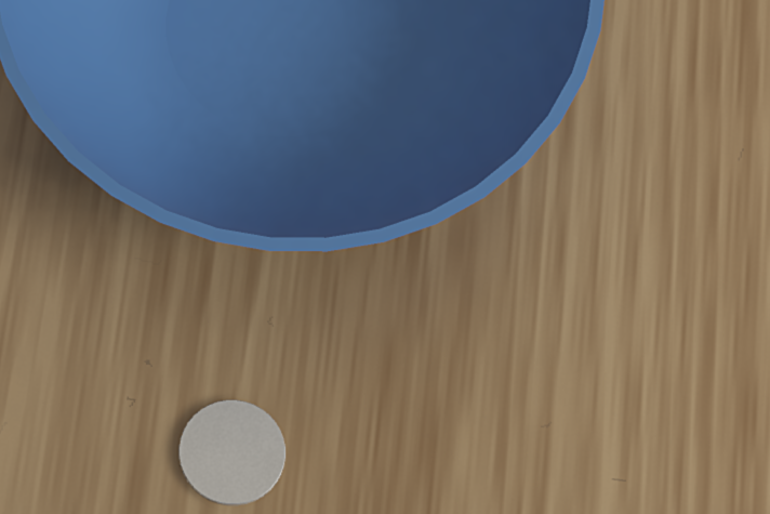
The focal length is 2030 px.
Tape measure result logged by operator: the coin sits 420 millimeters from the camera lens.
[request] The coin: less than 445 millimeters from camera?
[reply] Yes
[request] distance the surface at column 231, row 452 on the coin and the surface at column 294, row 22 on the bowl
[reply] 97 millimeters
